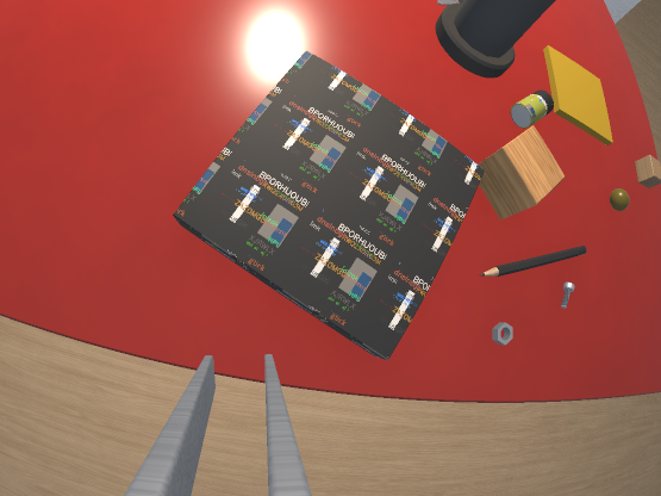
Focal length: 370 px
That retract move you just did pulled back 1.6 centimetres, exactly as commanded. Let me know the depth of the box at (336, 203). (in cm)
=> Somewhere near 24.2 centimetres.
